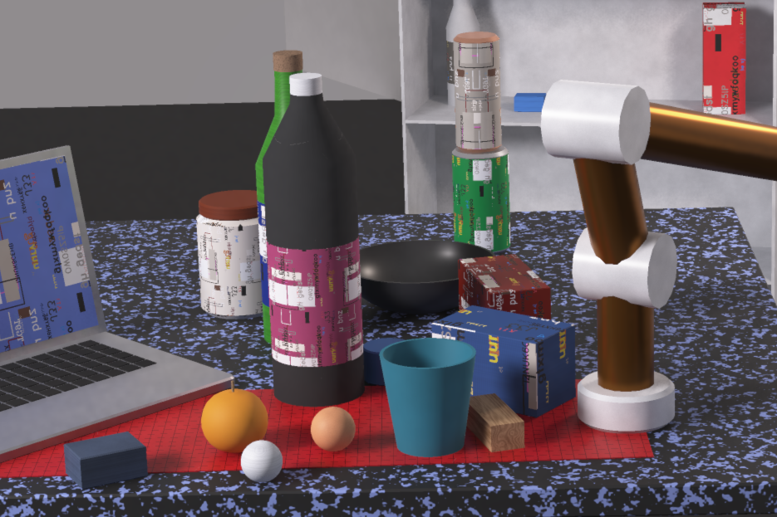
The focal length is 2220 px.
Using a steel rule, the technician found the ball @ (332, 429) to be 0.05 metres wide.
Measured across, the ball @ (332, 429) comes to 0.05 metres.
